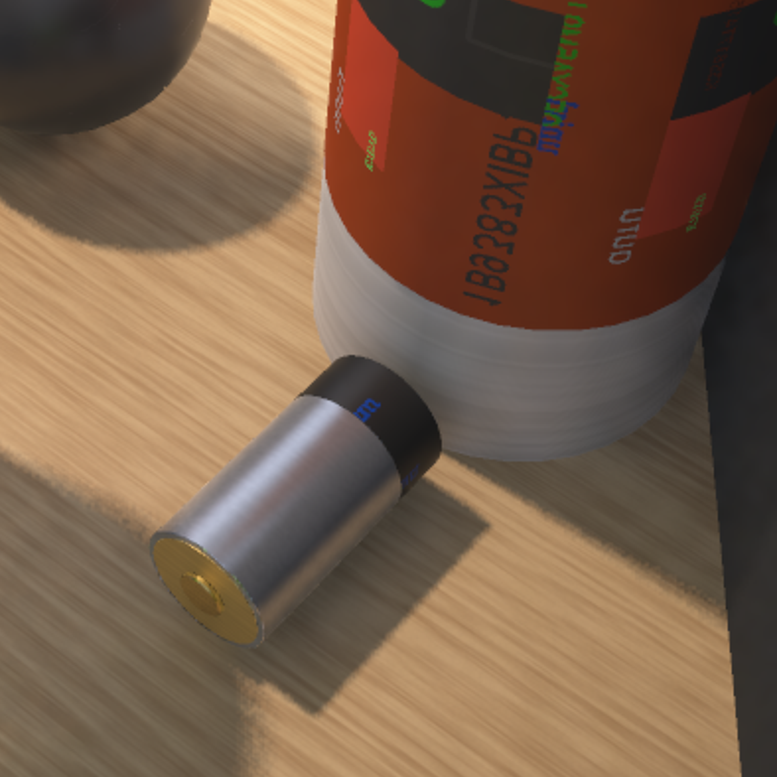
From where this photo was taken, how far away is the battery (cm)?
Around 31.9cm.

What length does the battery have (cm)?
Around 5.5cm.

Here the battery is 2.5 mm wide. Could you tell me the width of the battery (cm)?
I think there's been a mix-up: it looks like 2.5cm, not 2.5 mm.

